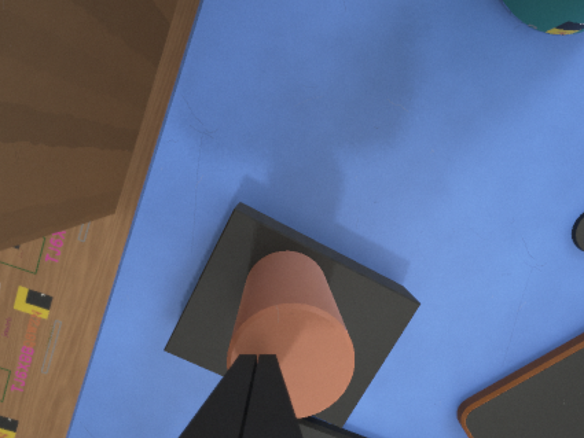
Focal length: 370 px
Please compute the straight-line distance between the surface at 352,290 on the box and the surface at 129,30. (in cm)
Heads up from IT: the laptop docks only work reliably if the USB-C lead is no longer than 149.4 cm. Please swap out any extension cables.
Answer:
64.2 cm
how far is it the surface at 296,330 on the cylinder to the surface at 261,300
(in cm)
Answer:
1.4 cm
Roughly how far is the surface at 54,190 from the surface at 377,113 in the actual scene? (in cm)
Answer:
55.4 cm
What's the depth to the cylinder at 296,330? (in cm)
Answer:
9.6 cm
